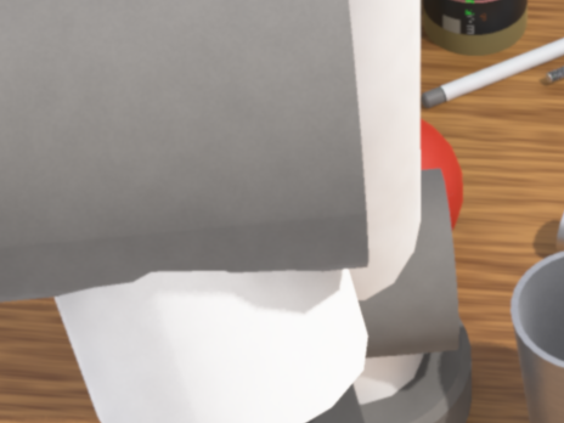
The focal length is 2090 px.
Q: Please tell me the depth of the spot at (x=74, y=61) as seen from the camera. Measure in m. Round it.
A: Approx. 0.39 m
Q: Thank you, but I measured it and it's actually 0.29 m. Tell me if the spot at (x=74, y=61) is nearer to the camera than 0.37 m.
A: Yep
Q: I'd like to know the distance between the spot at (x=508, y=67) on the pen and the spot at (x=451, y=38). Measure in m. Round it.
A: Approx. 0.03 m
